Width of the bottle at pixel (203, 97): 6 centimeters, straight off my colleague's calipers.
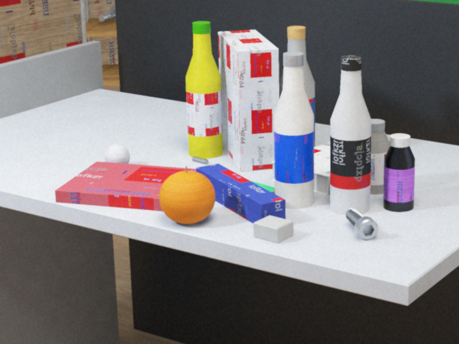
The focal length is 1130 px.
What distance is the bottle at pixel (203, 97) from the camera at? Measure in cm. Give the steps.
Real size = 6.0 cm (from the question)
Edges: (186, 90), (220, 89)
Apparent size = sqrt((220 - 186)**2 + (90 - 89)**2) = 34 px
Depth = focal length * real size / apparent size = 1130 * 6.0 / 34 = 199.4 cm
